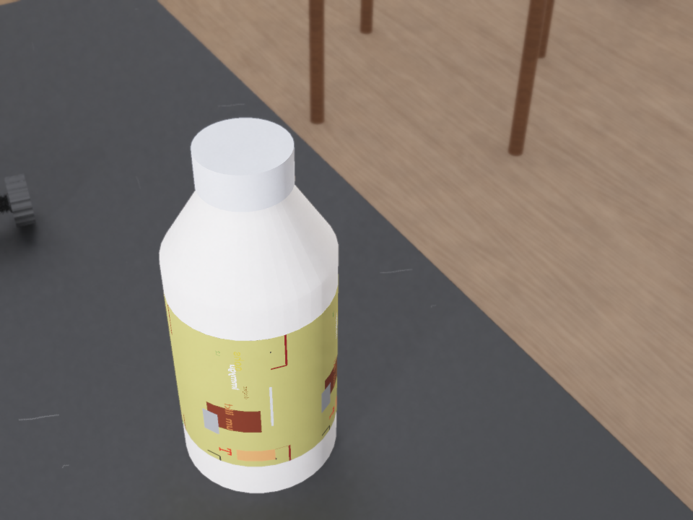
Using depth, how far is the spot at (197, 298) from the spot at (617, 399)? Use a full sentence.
The vector from the spot at (197, 298) to the spot at (617, 399) has a length of 113.3 centimetres.
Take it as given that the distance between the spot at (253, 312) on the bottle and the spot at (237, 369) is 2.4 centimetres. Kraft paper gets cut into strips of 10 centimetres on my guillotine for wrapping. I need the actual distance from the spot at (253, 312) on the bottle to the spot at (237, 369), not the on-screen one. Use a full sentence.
Between the spot at (253, 312) on the bottle and the spot at (237, 369), the distance is 2.4 centimetres.
